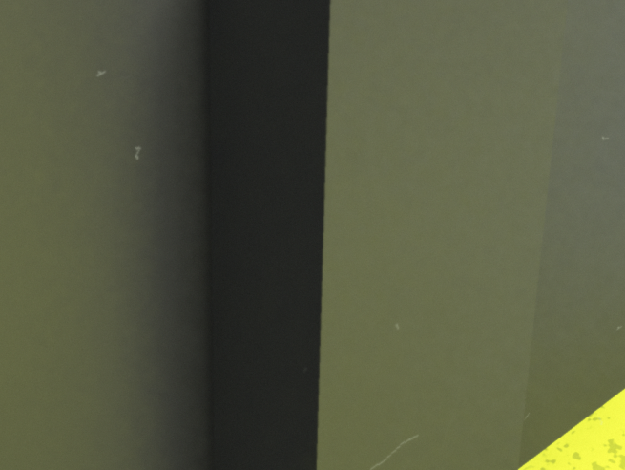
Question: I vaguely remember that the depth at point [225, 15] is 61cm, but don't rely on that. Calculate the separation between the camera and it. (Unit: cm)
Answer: Around 37.4 cm

